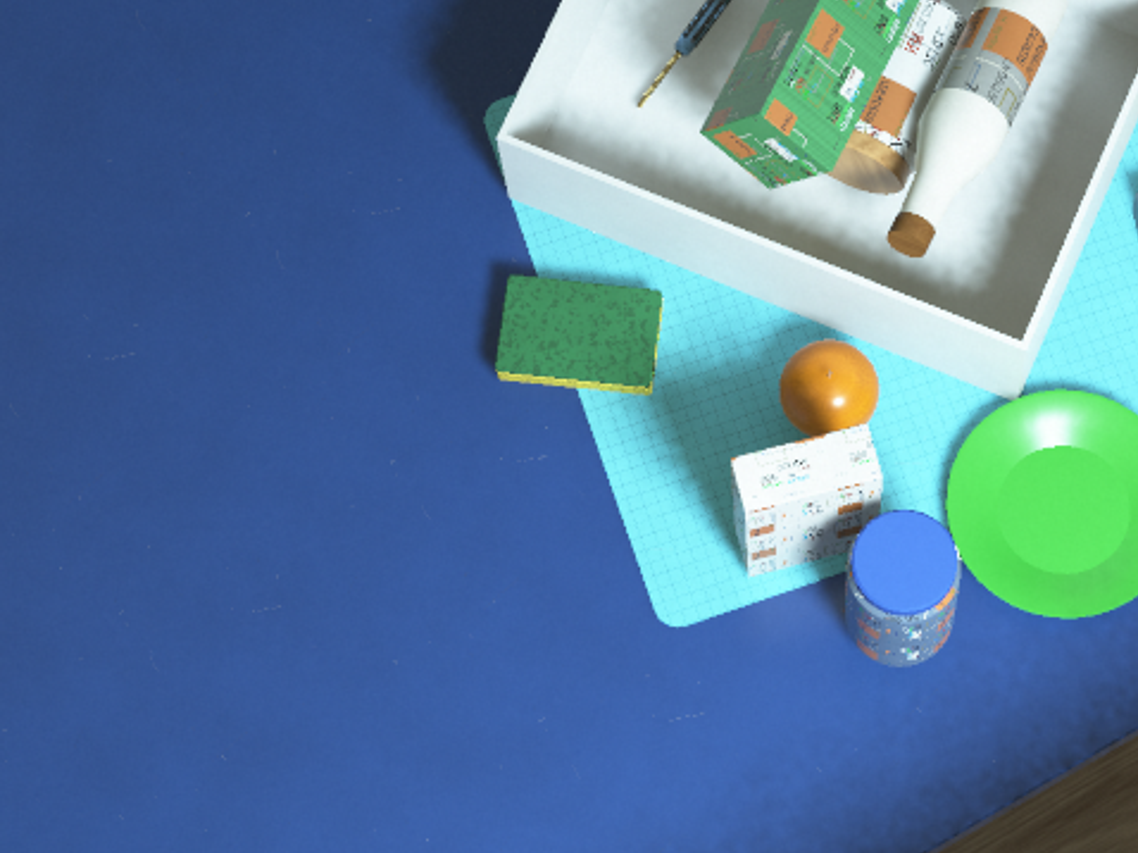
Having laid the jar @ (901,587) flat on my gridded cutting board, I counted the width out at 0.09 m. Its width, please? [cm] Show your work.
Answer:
Actual span = 9.0 cm (given)
Answer: 9.0 cm
